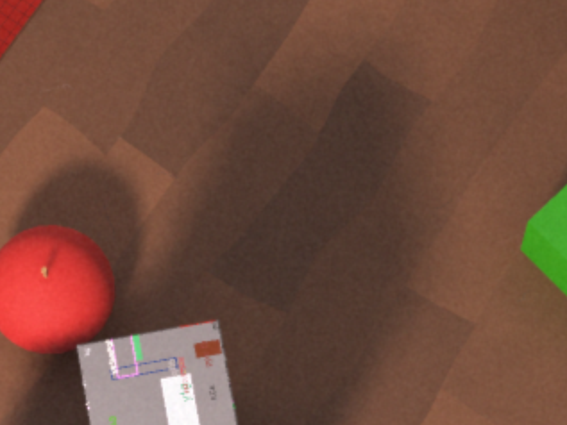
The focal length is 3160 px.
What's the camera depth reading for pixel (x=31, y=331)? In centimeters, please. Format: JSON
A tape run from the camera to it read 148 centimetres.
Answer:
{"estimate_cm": 148}
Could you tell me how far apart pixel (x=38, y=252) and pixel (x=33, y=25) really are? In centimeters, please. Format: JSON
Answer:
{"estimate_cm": 14}
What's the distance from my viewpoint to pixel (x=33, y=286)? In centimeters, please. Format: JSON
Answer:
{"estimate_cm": 147}
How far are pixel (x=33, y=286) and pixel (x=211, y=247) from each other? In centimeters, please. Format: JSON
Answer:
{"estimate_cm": 10}
